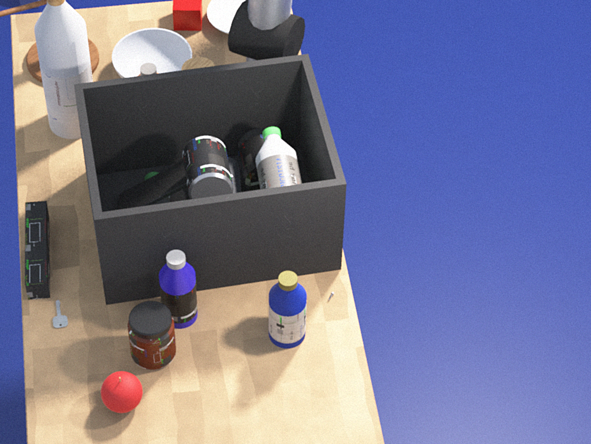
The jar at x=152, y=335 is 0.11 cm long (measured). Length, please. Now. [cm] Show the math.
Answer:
0.11 cm can't be right, so I'll go by the picture.
Distance from the camera ≈ 239.5 cm
Edges: (148, 300), (154, 368)
Apparent size = sqrt((154 - 148)^2 + (368 - 300)^2) = 68 px
Focal length ≈ 1510 px
Actual size = distance from the camera * apparent size / focal length = 239.5 * 68 / 1510 = 10.8 cm
